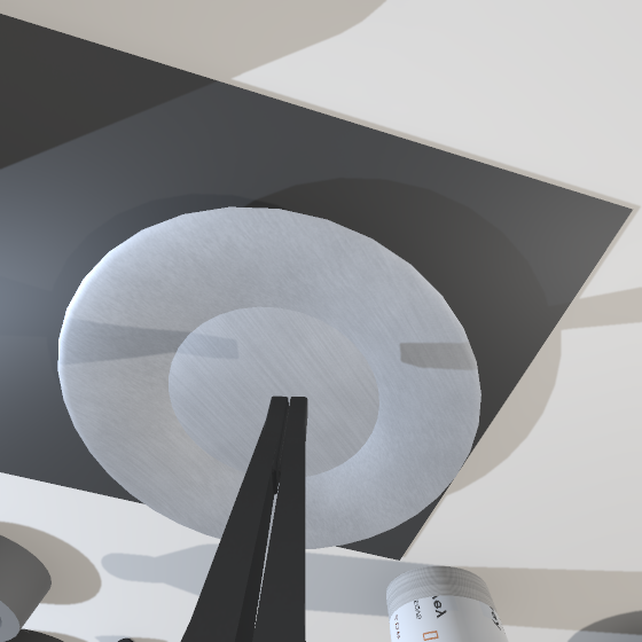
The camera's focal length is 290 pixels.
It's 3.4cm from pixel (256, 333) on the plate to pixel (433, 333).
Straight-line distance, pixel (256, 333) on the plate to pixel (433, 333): 3.4cm.
